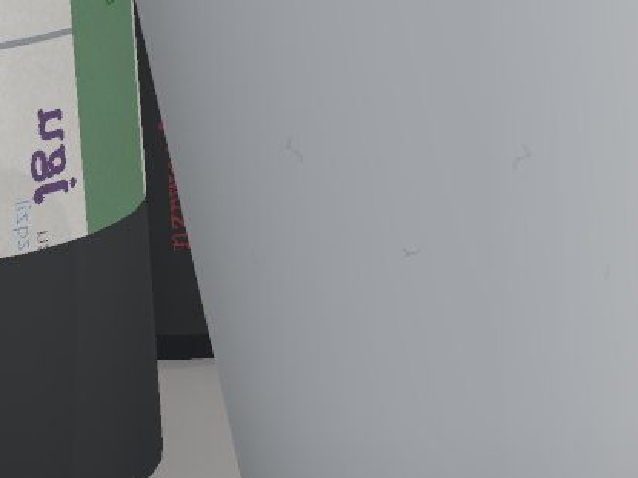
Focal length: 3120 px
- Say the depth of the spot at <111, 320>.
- 44.5 cm.
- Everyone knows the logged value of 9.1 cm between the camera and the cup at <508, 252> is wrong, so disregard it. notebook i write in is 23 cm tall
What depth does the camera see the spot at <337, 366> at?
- 35.2 cm.
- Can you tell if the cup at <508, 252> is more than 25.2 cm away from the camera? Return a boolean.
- True
